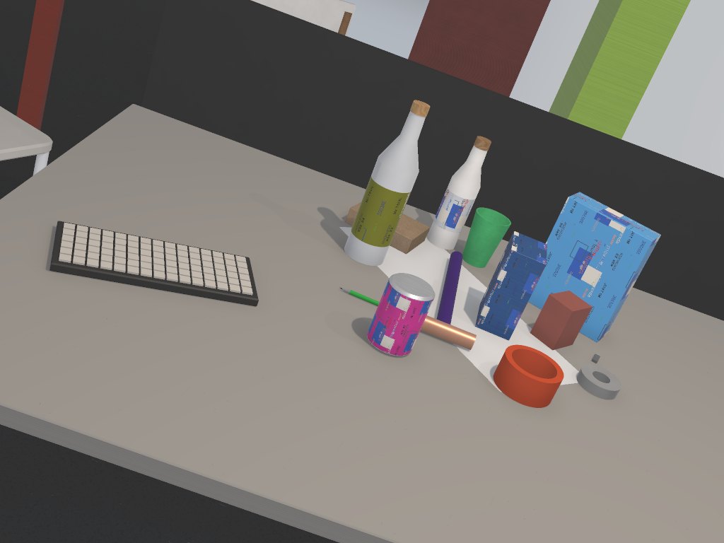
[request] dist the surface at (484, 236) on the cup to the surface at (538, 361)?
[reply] Approx. 0.37 m
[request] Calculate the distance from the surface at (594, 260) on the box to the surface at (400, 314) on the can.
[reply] Approx. 0.48 m
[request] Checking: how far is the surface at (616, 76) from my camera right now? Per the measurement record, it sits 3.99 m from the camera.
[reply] 3.99 m
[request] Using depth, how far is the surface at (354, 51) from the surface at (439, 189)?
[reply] Approx. 0.37 m
